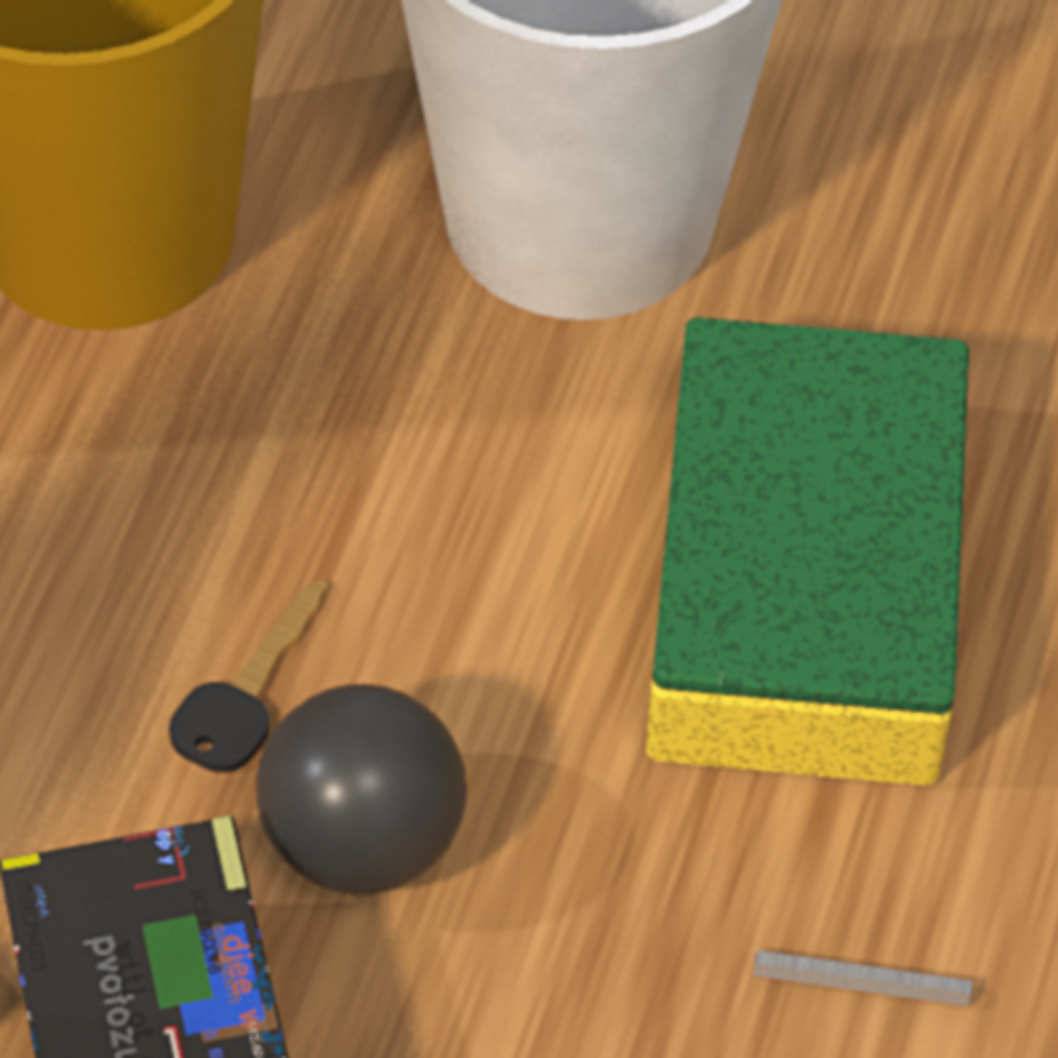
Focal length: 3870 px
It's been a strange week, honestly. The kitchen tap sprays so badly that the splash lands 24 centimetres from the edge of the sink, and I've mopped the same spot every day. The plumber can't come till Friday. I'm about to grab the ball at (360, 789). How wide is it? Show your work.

Depth ≈ 77.2 cm
Opposite edges: (267, 836), (455, 742)
Size in pixels = √((455 − 267)² + (836 − 742)²) = 210 px
Physical size = depth × size in pixels ÷ focal length = 77.2 × 210 ÷ 3870 = 4.2 cm
